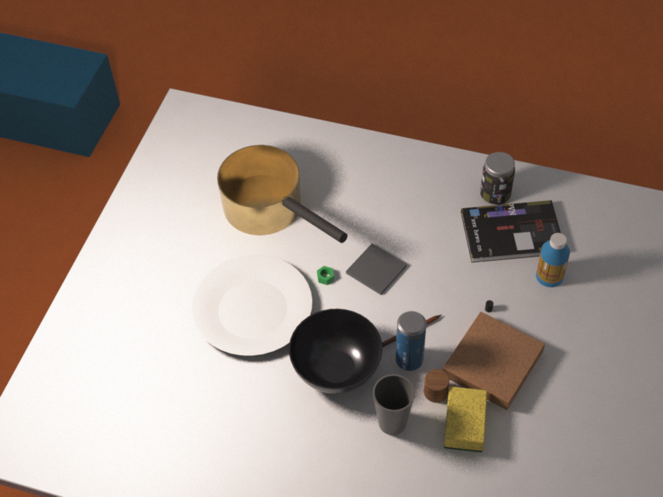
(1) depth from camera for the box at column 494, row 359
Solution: Roughly 6.6 feet.
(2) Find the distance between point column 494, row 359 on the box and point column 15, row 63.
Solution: Roughly 6.9 feet.
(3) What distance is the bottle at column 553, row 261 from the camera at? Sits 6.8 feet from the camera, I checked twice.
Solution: 6.8 feet.
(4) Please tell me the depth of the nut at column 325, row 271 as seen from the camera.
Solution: Roughly 7.1 feet.
